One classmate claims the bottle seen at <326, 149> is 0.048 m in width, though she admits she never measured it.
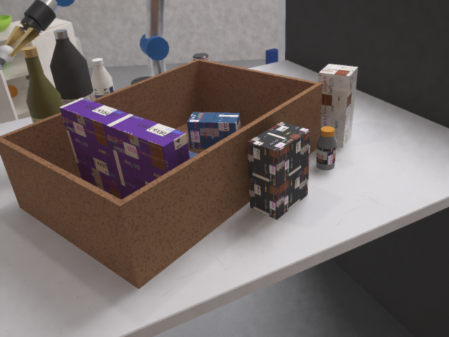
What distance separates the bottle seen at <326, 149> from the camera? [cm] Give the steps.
Physical span ≈ 4.0 cm
Endpoints: (317, 147), (335, 149)
Apparent span = √((335 − 317)² + (149 − 147)²) = 18 px
Focal length ≈ 430 px
Distance = focal length × physical span / apparent span = 430 × 4.0 / 18 = 95.6 cm
